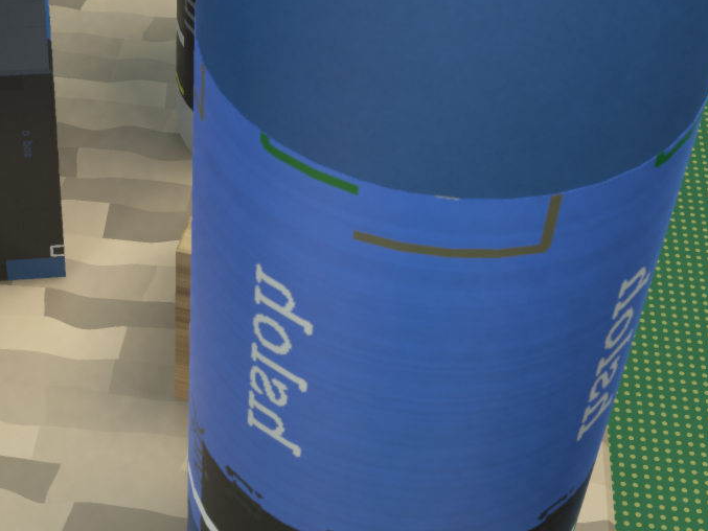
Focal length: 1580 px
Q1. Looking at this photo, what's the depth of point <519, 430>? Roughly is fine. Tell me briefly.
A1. Measured from the camera, point <519, 430> is 0.25 meters away.

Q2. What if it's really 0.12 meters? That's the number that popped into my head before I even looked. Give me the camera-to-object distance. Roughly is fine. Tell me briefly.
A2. The distance from the camera to point <519, 430> is 0.25 meters.

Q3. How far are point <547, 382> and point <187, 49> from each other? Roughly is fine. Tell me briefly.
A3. The vector from point <547, 382> to point <187, 49> has a length of 0.2 meters.

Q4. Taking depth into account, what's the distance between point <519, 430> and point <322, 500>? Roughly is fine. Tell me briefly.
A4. Between point <519, 430> and point <322, 500>, the distance is 0.04 meters.

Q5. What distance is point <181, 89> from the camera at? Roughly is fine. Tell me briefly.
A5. Point <181, 89> is at a depth of 0.43 meters.

